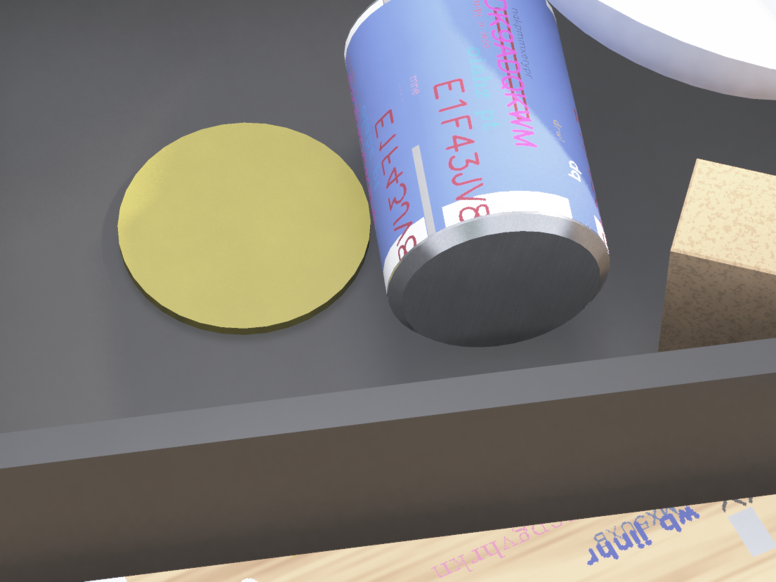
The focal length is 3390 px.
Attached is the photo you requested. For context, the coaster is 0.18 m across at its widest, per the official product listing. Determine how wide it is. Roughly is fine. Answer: 0.18 m
